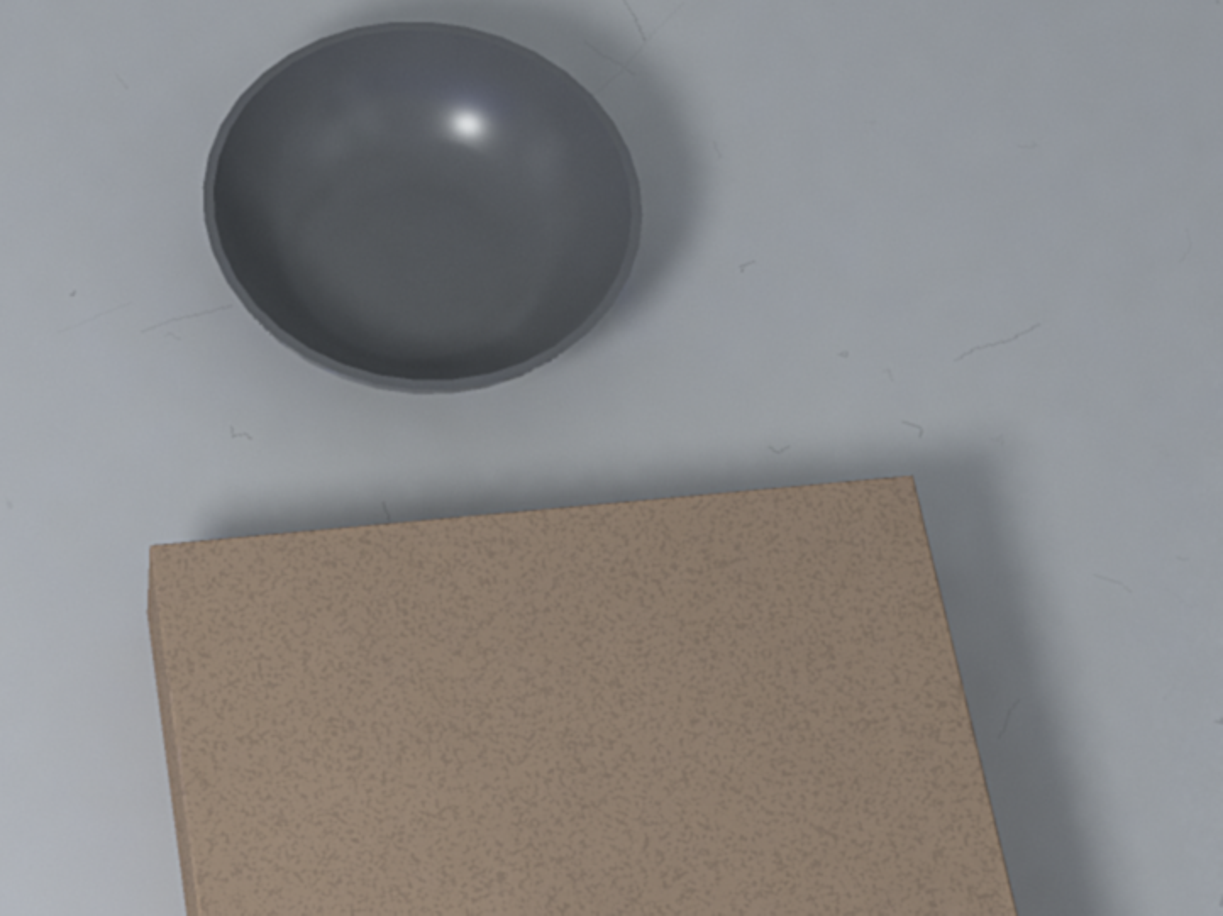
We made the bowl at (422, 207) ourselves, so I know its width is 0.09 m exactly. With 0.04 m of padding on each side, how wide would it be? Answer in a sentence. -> That comes to 0.17 m.
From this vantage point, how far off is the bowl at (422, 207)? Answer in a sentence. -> The bowl at (422, 207) is at a depth of 0.95 m.
